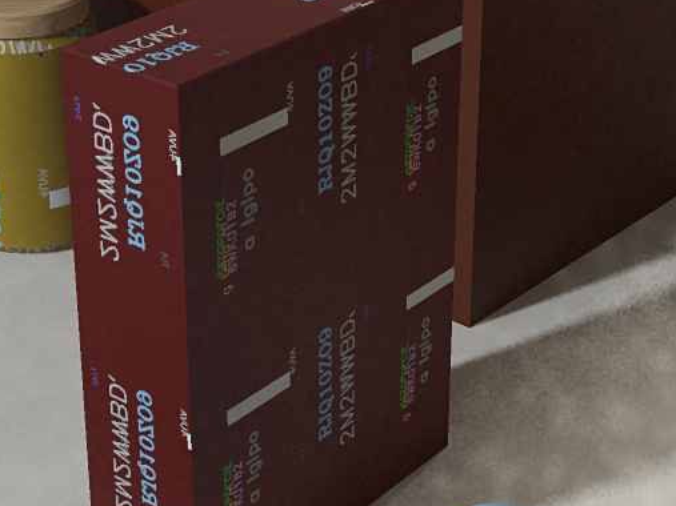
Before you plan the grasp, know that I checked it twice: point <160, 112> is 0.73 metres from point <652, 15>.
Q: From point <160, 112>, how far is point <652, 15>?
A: 0.73 metres
